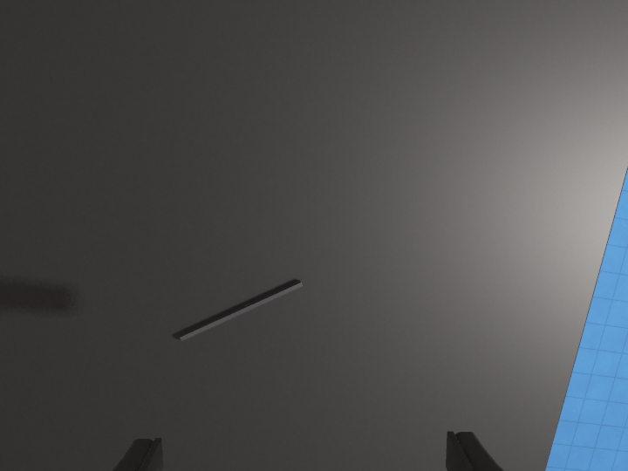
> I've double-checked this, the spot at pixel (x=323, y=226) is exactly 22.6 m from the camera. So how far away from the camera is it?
Roughly 22.6 cm. The 22.6 m figure must have the wrong number or unit.
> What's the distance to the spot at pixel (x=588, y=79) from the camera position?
22.6 cm.
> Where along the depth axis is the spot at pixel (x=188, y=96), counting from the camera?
21 cm.
